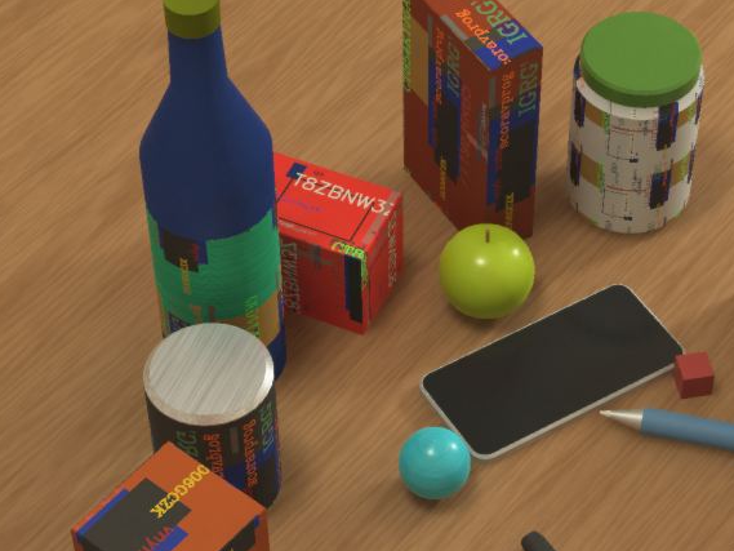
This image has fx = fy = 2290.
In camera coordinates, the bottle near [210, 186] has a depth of 4 feet.
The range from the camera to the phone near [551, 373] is 5 feet.
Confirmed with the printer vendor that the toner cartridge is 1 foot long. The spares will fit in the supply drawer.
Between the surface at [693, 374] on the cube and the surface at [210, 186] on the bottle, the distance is 1 foot.
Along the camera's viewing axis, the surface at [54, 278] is 5 feet out.
